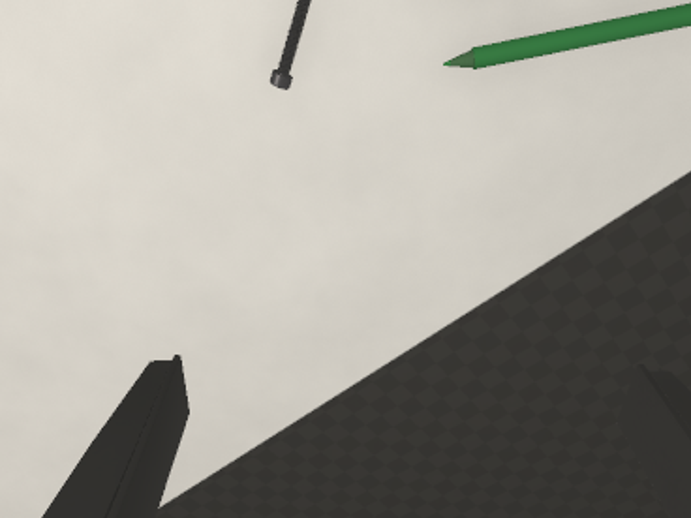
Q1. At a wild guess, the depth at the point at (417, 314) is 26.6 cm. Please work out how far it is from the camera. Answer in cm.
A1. 34.1 cm

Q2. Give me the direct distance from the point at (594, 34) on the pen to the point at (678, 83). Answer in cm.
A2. 5.2 cm

